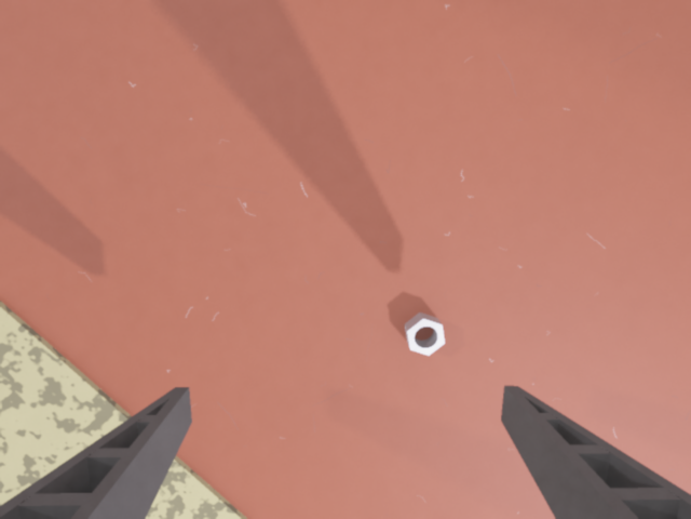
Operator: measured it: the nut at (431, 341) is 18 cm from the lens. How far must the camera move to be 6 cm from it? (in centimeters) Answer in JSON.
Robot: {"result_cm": 12}
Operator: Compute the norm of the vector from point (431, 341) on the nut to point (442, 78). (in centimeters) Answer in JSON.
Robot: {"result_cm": 10.3}
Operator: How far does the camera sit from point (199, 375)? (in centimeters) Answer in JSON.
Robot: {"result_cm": 18.5}
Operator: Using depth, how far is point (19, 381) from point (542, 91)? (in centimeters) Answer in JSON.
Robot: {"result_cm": 24}
